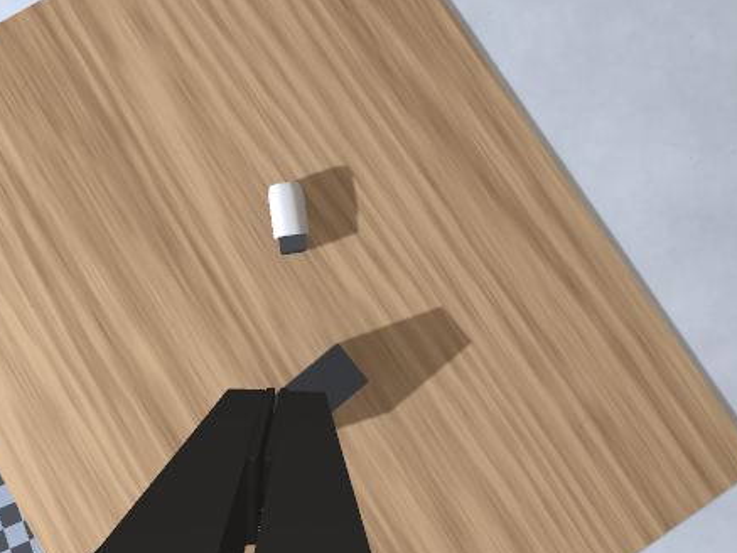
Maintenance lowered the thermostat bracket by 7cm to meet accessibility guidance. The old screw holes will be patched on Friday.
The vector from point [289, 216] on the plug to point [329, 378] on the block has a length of 10cm.
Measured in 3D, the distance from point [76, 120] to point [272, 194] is 15cm.
